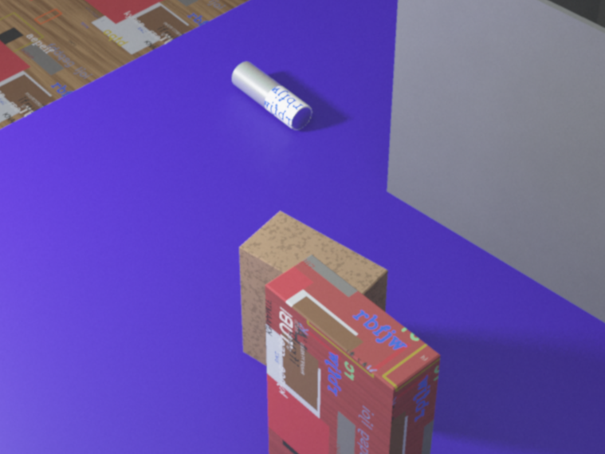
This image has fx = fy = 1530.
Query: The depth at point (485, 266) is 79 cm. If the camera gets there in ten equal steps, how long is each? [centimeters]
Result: 7.9
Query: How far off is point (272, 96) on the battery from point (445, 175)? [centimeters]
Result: 12.7
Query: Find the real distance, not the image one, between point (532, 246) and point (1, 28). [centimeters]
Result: 117.7
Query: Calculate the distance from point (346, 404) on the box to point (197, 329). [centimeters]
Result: 17.9
